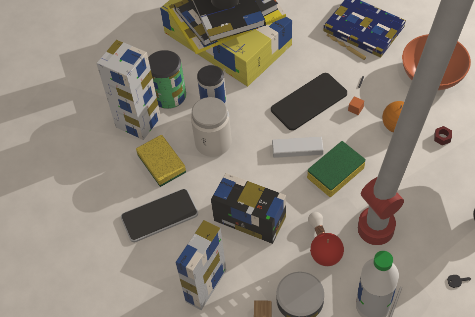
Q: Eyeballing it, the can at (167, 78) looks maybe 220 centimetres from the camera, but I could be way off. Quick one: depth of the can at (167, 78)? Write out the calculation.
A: Physical size ≈ 12.4 cm
Edges: (162, 50), (174, 107)
Size in pixels = √((174 - 162)² + (107 - 50)²) = 58 px
Focal length ≈ 790 px
Depth = focal length × physical size / size in pixels = 790 × 12.4 / 58 = 168.9 cm
